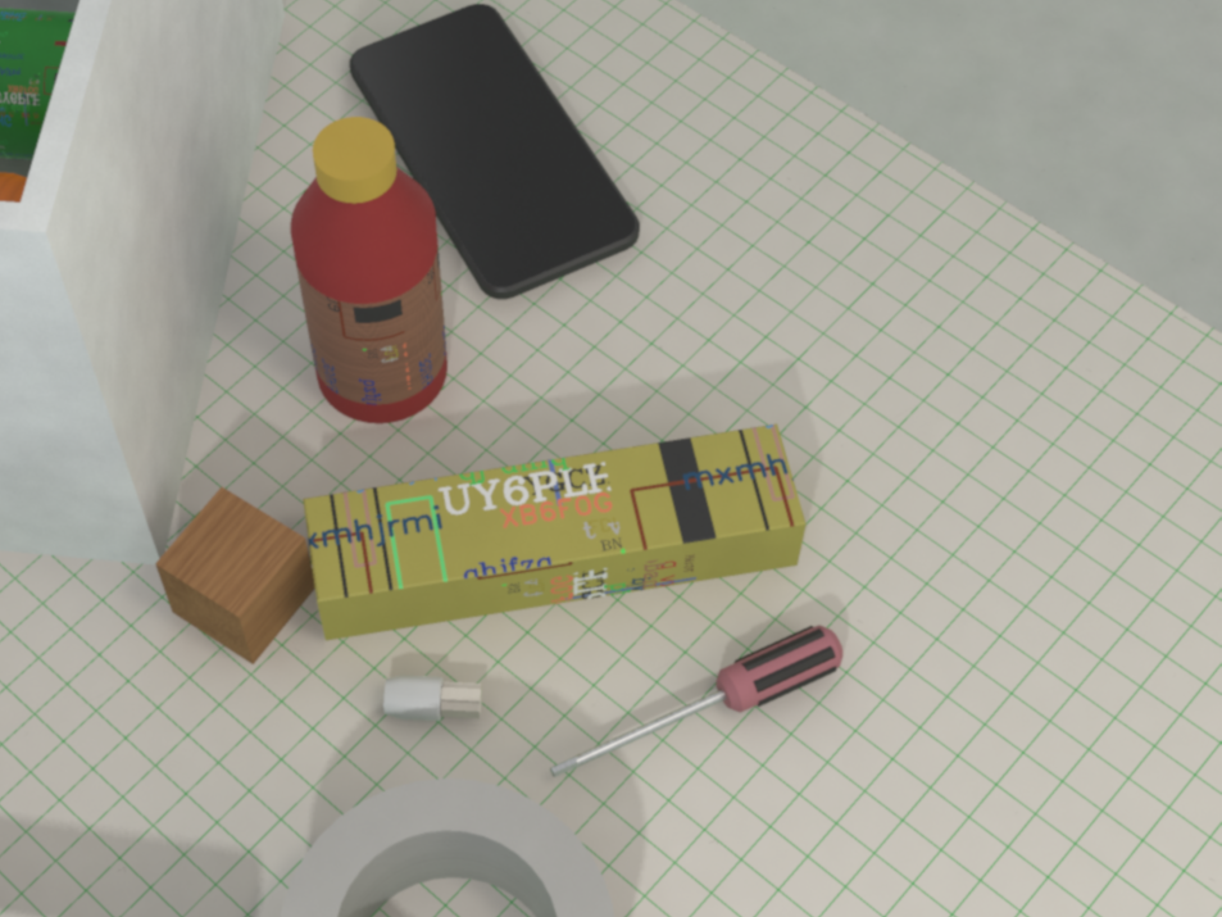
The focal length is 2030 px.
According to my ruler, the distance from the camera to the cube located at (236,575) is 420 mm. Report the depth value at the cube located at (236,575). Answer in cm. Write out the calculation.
Distance from the camera = 42.0 cm, as given
So the depth is 42.0 cm.
